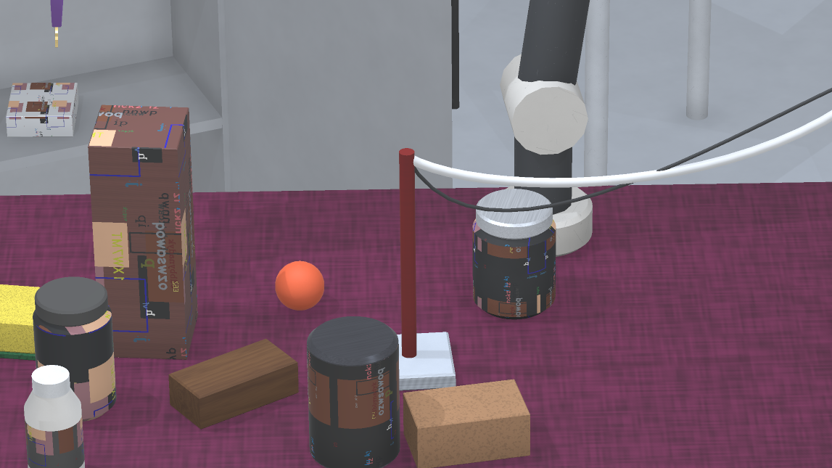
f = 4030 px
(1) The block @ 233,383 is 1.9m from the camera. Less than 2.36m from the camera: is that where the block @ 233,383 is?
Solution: Yes.
